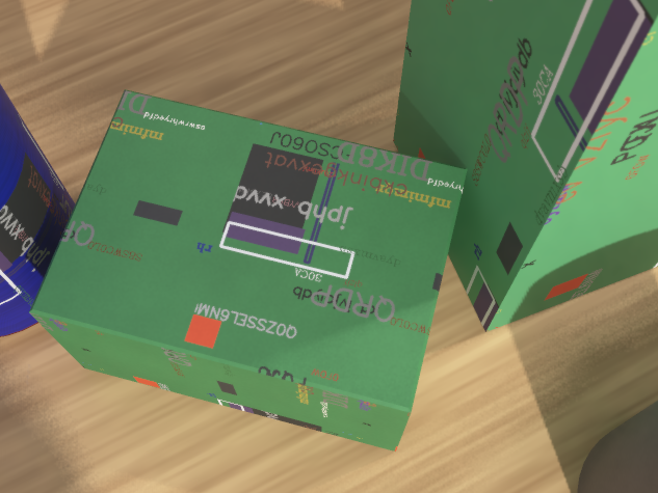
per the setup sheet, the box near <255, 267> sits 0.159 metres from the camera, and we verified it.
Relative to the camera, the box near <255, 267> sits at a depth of 0.159 metres.
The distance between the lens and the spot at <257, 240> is 0.161 metres.
